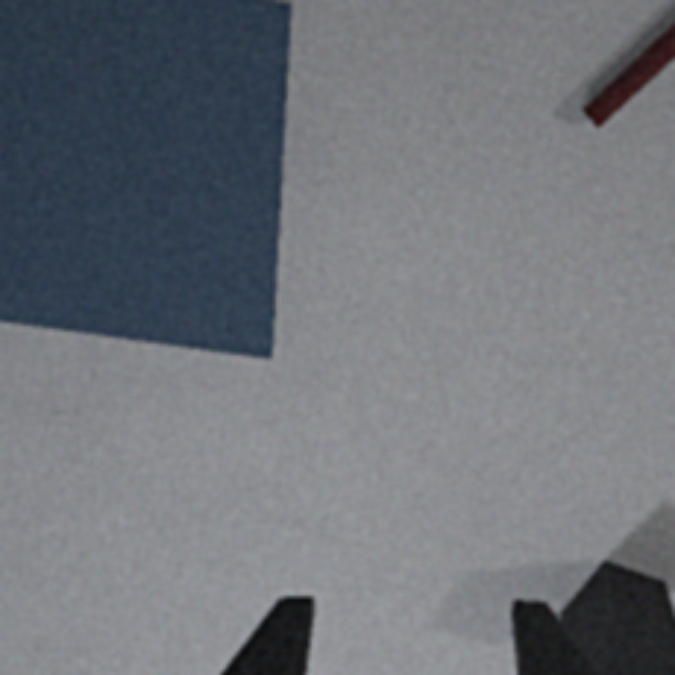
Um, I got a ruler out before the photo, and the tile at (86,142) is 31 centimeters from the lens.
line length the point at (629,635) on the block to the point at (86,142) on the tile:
32 centimeters.
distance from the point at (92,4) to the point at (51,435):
20 centimeters.
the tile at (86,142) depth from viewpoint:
31 centimeters.
